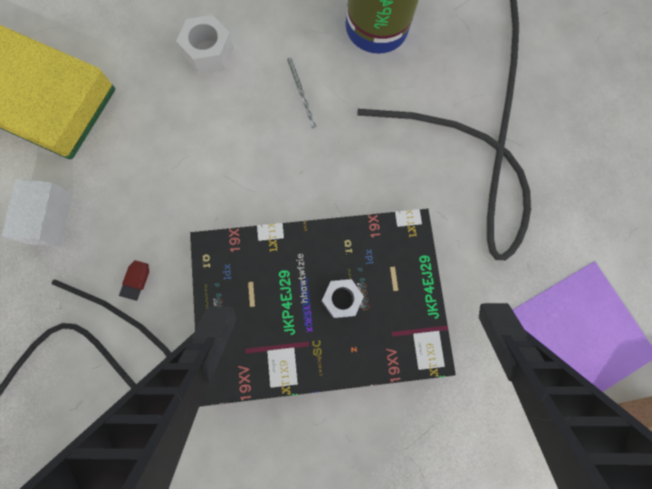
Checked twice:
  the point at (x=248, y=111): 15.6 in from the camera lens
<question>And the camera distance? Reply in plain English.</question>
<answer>Along the camera's viewing axis, the point at (x=248, y=111) is 15.6 in out.</answer>
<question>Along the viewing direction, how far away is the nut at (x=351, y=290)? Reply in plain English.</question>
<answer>Along the camera's viewing axis, the nut at (x=351, y=290) is 13 in out.</answer>
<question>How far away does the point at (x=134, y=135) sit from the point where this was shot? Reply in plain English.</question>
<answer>The range from the camera to the point at (x=134, y=135) is 15.3 in.</answer>
